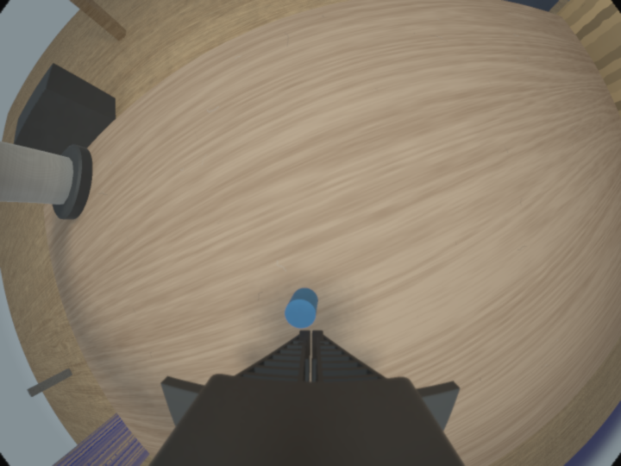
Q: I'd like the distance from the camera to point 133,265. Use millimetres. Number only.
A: 174
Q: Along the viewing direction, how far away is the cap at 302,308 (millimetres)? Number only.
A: 133
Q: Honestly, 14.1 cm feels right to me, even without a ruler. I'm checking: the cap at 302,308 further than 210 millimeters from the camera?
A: no
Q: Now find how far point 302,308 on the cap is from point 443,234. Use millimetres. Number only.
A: 112
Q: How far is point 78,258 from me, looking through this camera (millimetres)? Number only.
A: 183
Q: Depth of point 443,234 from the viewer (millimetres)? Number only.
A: 154
